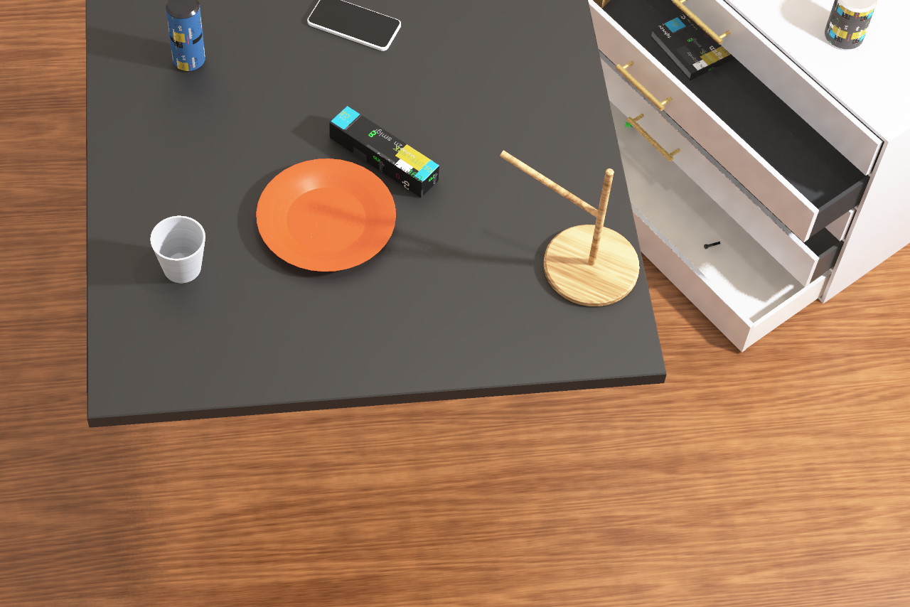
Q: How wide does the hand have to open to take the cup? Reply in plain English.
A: 8cm or so.
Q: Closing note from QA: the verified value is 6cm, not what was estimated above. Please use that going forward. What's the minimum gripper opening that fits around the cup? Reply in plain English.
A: 6cm
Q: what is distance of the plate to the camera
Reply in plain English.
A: 217cm from the camera.
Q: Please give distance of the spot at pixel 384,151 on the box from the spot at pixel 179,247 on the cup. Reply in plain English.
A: 28cm
